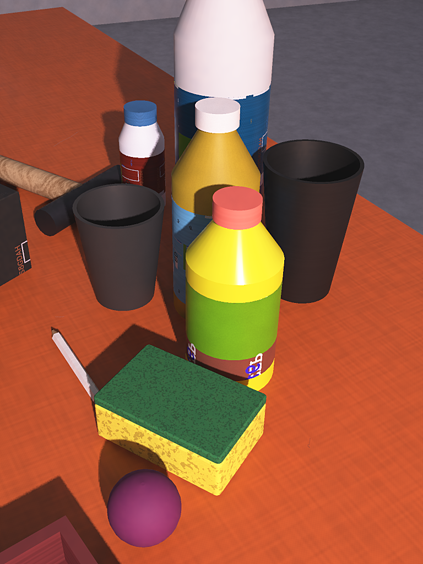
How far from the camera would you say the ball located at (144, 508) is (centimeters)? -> around 33.9 cm
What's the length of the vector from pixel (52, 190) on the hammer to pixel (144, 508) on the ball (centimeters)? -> around 38.7 cm
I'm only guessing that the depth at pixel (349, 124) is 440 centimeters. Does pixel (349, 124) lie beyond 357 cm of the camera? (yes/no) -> no
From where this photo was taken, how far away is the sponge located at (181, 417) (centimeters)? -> around 39.1 cm
